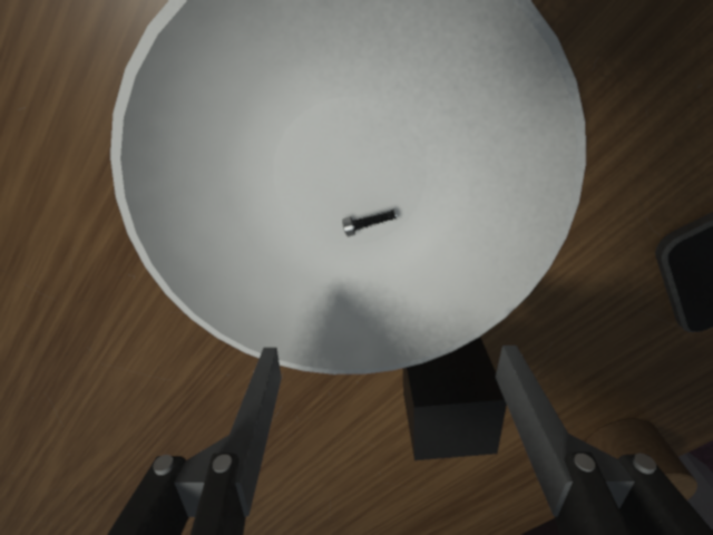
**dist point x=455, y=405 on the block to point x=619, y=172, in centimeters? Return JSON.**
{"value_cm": 13.7}

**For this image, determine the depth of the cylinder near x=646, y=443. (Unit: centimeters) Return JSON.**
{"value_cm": 27.2}

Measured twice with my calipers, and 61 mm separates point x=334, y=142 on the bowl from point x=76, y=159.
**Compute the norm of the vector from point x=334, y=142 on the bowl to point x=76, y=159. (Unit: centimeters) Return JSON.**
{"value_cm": 6.1}

